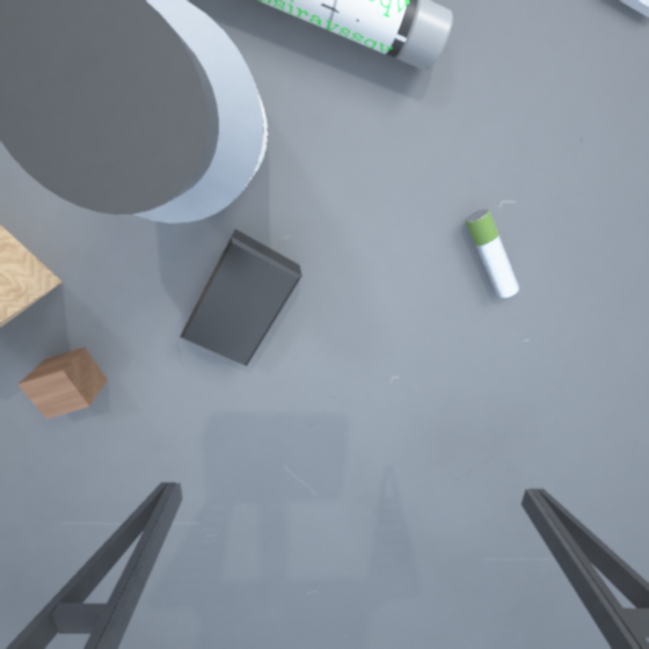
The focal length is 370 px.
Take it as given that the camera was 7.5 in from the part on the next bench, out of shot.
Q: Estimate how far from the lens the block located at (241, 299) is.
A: It's about 6 in away.
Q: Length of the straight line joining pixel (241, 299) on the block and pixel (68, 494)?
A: Straight line: 6.6 in.
